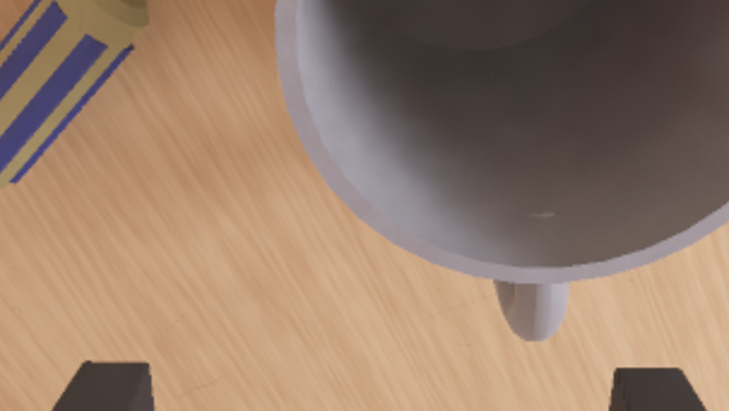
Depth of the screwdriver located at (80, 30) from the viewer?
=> 22.3 cm
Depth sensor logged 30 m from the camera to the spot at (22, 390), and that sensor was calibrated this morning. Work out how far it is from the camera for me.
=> Roughly 30.1 cm. The 30 m figure must have the wrong number or unit.
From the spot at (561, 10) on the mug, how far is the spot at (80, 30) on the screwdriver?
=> 11.5 cm
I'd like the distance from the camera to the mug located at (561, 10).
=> 24.1 cm
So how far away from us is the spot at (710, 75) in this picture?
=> 17.5 cm
